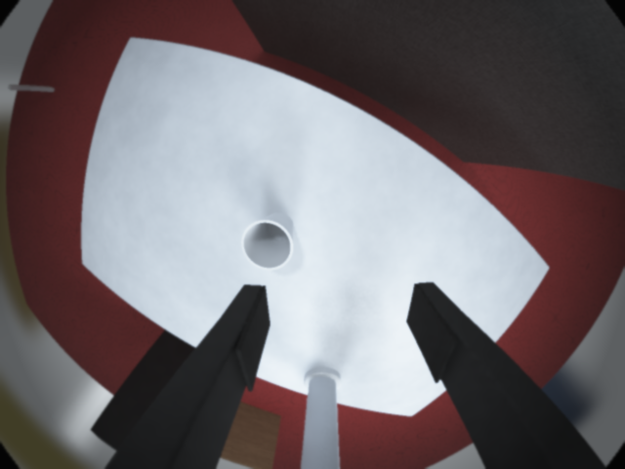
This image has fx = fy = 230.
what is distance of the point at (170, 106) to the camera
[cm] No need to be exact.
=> 32 cm
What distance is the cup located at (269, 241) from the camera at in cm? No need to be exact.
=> 37 cm
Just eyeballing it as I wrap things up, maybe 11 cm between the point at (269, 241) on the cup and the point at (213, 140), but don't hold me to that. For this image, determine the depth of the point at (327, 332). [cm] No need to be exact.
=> 44 cm
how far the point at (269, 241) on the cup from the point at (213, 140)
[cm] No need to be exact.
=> 19 cm
